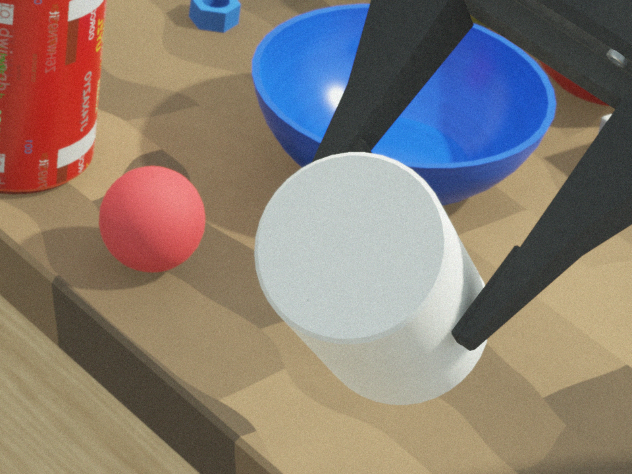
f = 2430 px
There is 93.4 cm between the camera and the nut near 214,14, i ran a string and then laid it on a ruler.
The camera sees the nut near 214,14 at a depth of 93.4 cm.
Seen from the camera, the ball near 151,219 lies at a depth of 78.3 cm.
